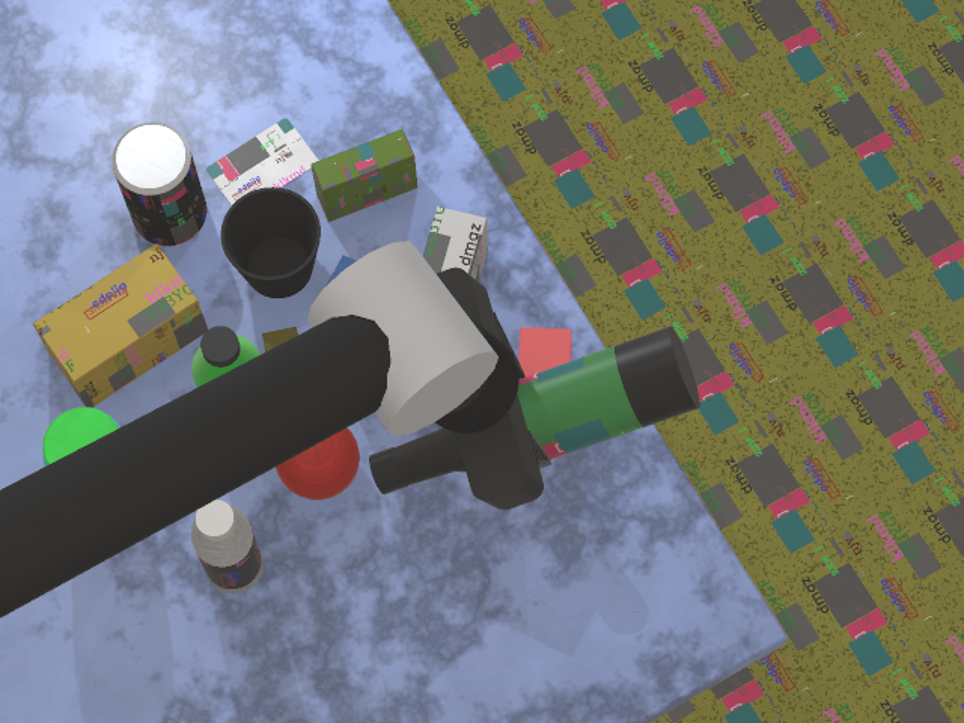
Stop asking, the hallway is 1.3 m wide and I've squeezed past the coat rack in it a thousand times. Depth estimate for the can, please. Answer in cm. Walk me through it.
Actual span ≈ 6.4 cm
Opposite edges: (122, 195), (196, 173)
Apparent span = sqrt((196 - 122)^2 + (195 - 173)^2) = 77 px
Focal length ≈ 2530 px
Distance from the camera = focal length * actual span / apparent span = 2530 * 6.4 / 77 = 210.3 cm
